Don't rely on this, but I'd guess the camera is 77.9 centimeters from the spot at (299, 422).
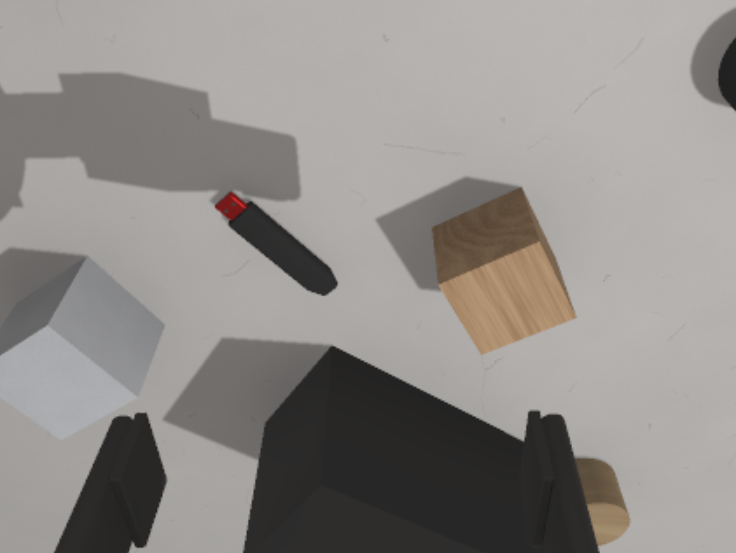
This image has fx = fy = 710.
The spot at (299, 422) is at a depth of 25.9 centimeters.
